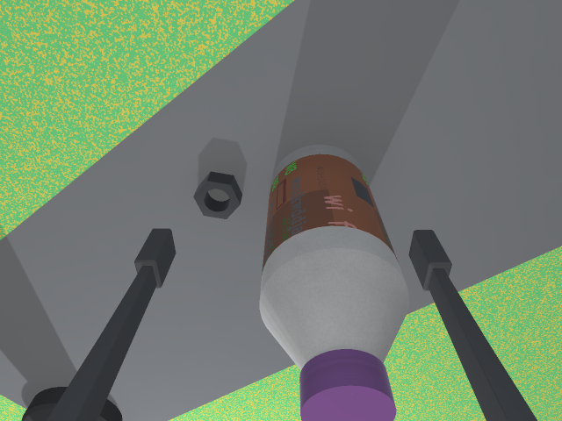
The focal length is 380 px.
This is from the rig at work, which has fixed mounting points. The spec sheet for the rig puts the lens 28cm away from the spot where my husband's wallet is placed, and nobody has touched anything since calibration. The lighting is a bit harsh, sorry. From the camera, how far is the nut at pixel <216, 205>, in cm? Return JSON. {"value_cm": 25}
